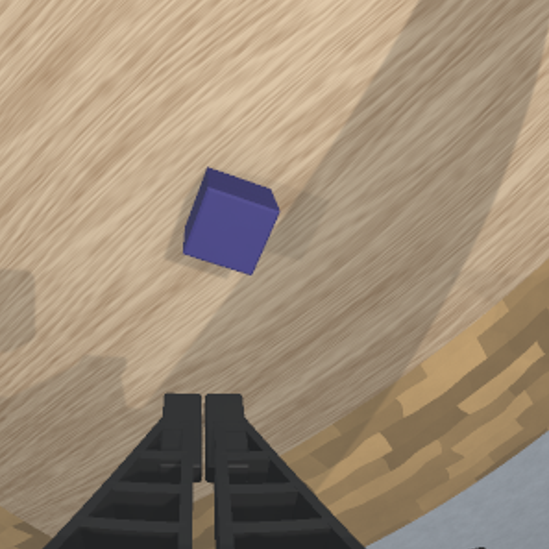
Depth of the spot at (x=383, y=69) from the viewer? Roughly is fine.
25 cm.
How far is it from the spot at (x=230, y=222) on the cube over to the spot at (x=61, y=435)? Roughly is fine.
23 cm.
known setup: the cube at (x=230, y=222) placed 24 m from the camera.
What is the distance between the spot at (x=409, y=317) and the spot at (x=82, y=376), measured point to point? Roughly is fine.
23 cm.
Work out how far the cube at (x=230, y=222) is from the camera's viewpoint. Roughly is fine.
It looks closer to 24 cm, so I'd double-check that 24 m.
